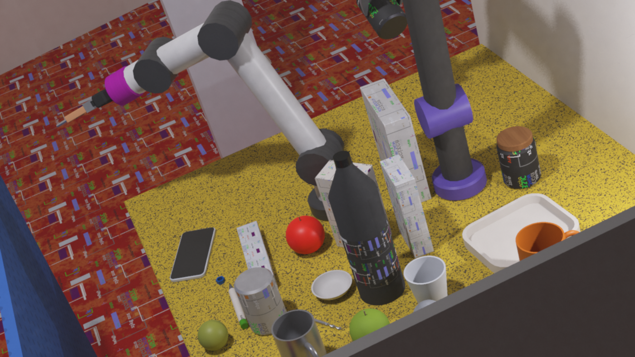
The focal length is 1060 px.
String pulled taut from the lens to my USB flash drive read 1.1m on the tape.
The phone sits 2.2m from the camera.
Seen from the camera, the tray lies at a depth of 2m.
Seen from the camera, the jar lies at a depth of 2.1m.
